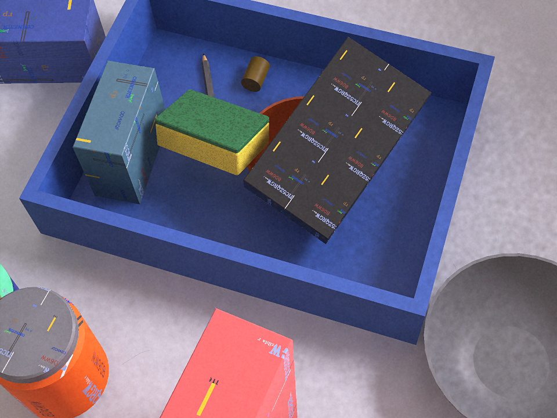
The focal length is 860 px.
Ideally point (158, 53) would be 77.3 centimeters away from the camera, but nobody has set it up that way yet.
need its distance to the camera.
100 centimeters
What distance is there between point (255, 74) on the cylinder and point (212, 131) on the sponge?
13.9 centimeters
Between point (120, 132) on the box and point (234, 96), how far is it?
17.7 centimeters
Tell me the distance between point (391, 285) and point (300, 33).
29.5 centimeters
